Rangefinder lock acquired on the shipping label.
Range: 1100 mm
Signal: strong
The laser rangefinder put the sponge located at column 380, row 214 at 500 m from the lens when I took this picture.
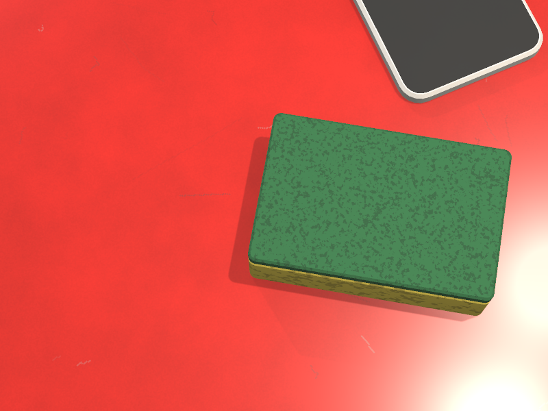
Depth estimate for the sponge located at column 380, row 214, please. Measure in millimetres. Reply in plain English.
That 500 m doesn't fit this picture. I'd estimate 500 mm.
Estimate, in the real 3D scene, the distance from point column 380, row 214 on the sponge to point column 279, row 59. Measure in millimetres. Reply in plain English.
They're about 99 mm apart.
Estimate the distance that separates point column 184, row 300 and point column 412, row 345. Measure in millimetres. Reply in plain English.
Estimated: 99 mm.
